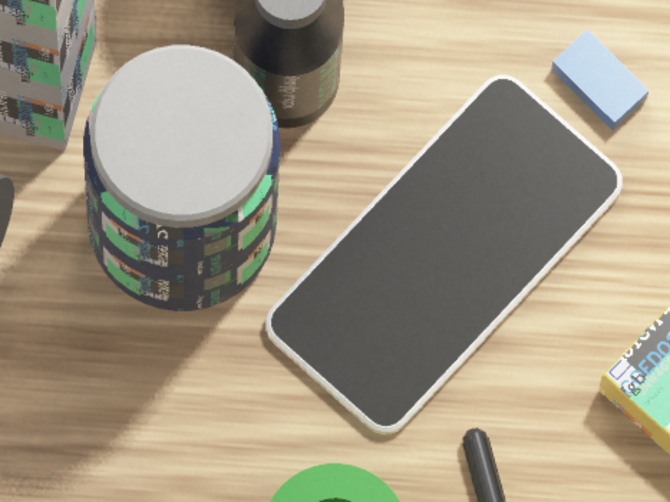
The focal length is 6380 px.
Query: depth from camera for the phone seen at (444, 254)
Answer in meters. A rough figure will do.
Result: 2.7 metres
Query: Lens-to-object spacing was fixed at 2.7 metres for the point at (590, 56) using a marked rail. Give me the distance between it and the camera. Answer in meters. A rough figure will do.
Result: 2.7 metres
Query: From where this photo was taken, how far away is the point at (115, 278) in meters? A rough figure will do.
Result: 2.7 metres
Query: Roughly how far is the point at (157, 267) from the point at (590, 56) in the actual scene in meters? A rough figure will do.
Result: 0.2 metres
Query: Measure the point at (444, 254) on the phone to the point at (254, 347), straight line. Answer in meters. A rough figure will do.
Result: 0.1 metres
